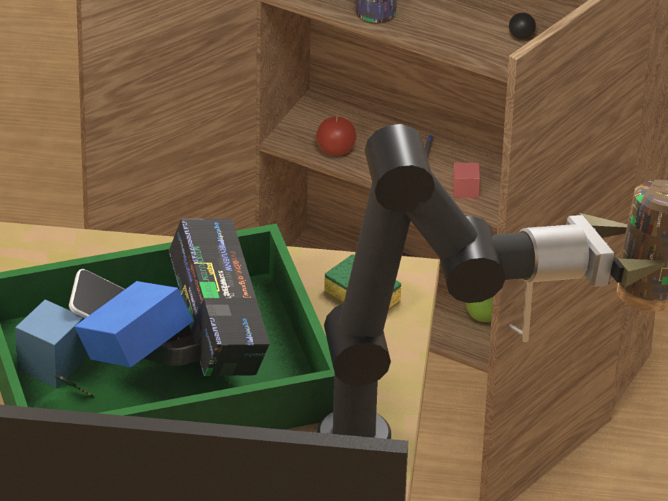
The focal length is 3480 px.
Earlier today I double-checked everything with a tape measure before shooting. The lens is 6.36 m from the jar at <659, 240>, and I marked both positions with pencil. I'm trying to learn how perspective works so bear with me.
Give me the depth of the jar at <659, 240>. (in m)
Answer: 6.36 m
